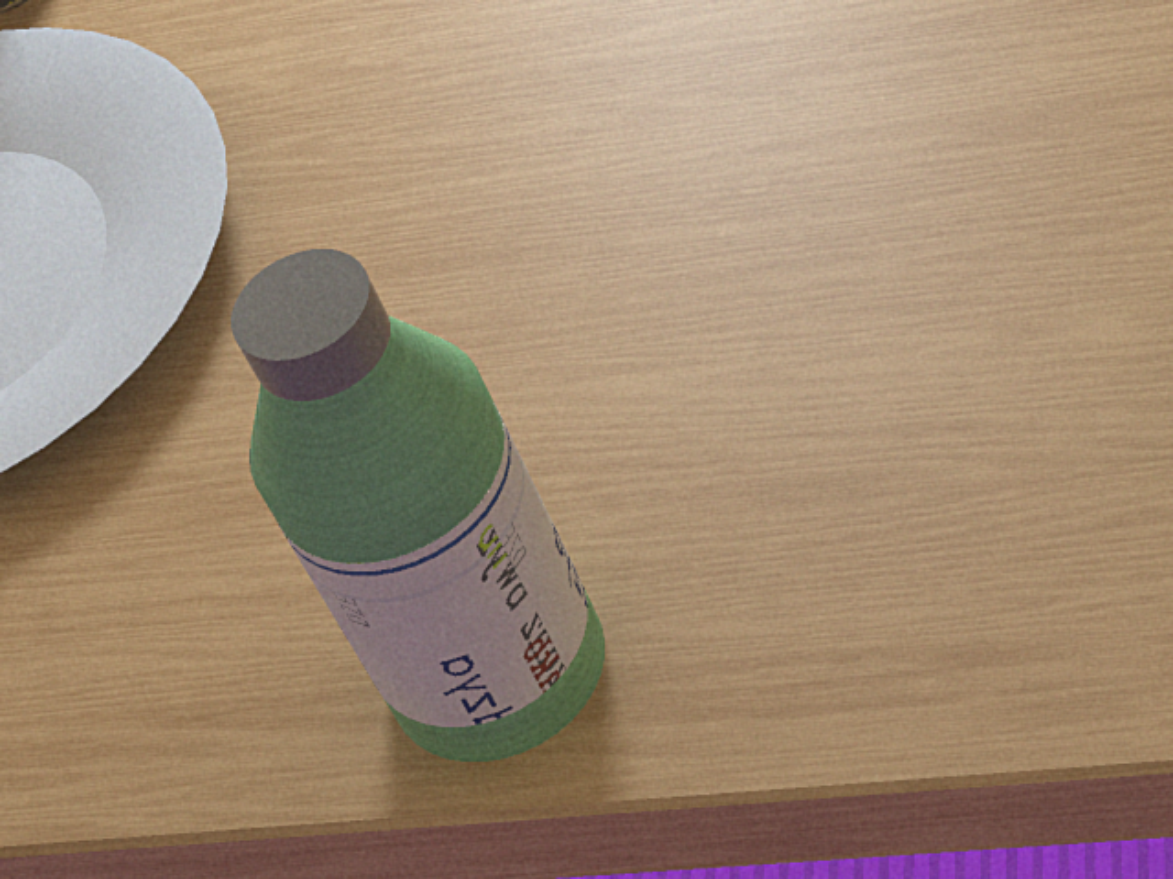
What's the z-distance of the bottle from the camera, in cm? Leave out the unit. 60.5
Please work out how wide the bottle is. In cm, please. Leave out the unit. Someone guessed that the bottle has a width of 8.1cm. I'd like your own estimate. 5.2
